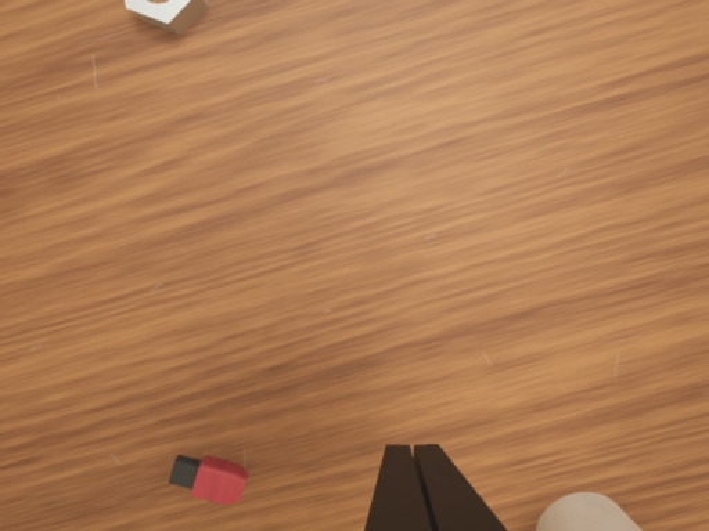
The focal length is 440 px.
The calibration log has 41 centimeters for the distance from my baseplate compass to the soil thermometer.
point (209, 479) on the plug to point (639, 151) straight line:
23.7 centimeters.
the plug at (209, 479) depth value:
20 centimeters.
